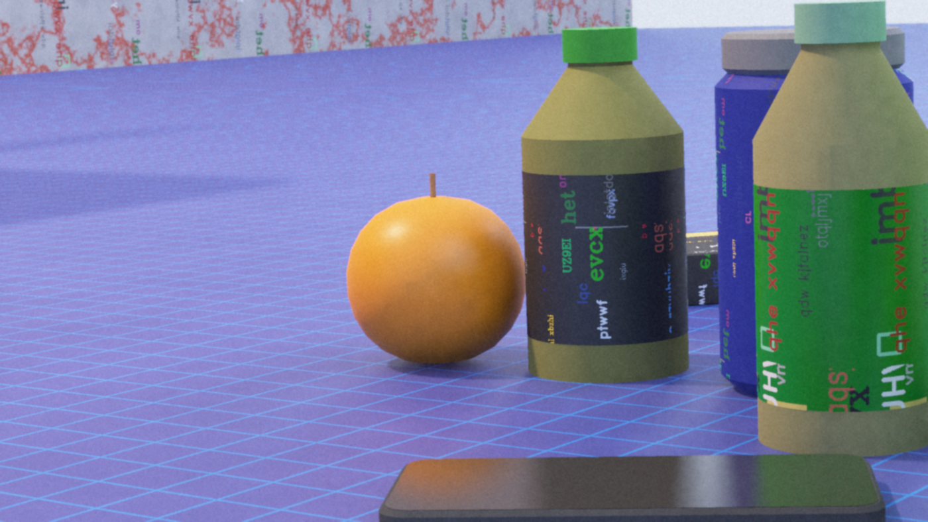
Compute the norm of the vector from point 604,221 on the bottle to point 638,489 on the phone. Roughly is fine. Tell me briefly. Somewhere around 22 cm.
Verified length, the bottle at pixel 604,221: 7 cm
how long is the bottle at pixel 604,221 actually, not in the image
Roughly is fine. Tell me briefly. 7 cm, as you mentioned.
